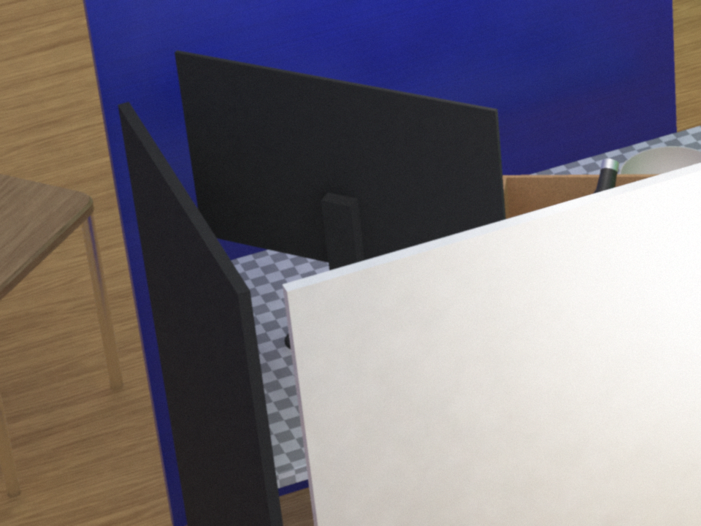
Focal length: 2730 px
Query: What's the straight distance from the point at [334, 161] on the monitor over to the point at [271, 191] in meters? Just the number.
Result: 0.15
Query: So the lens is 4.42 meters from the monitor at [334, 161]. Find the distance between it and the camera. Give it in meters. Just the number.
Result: 4.42
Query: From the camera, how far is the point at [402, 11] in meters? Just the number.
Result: 4.86
